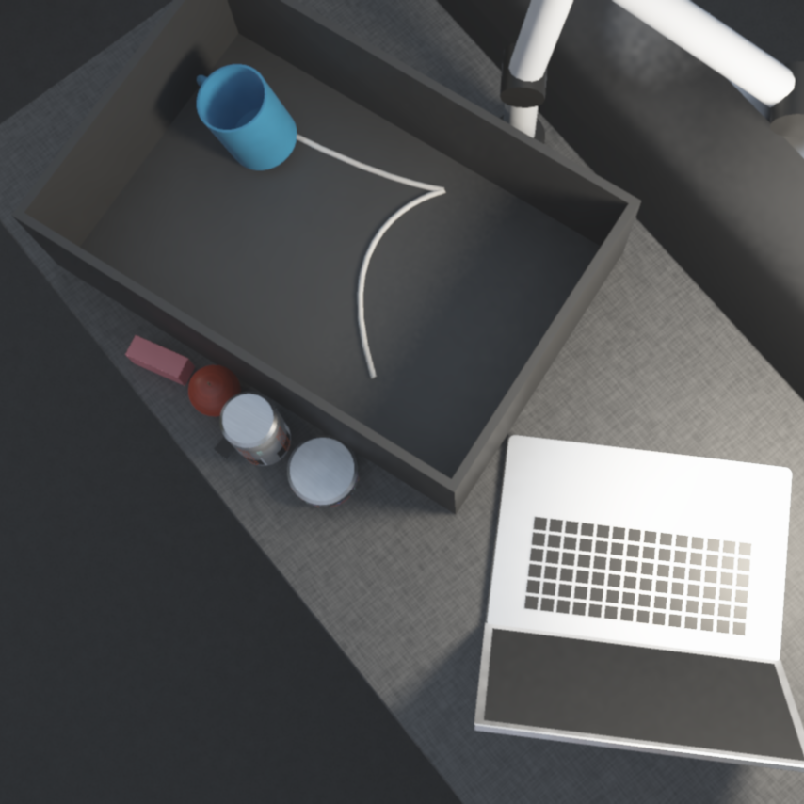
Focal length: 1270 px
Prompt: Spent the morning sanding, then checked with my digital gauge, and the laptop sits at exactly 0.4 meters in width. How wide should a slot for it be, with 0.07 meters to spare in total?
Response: That comes to 0.47 meters.

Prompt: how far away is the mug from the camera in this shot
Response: Depth: 1.87 meters.

